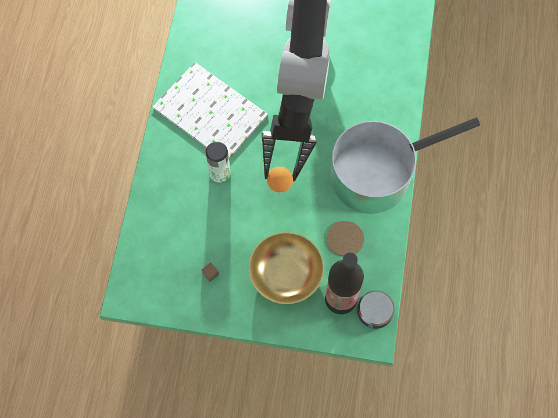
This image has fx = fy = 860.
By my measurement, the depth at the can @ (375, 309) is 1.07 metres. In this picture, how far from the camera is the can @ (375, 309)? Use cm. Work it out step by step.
Depth = 107.0 cm (given)
No estimate is needed, so the answer is 107.0 cm.
